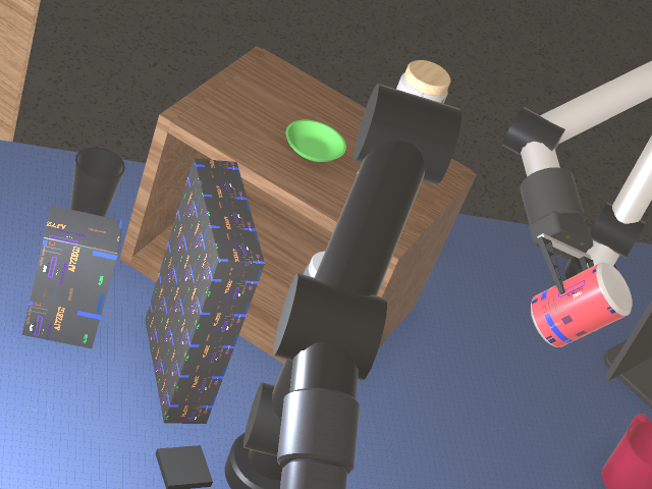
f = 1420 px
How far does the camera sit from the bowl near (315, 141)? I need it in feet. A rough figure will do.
6
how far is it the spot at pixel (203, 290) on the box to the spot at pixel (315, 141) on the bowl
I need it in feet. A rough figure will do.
1
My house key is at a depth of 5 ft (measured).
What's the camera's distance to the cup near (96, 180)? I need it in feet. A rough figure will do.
6
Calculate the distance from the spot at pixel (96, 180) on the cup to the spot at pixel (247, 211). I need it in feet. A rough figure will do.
1
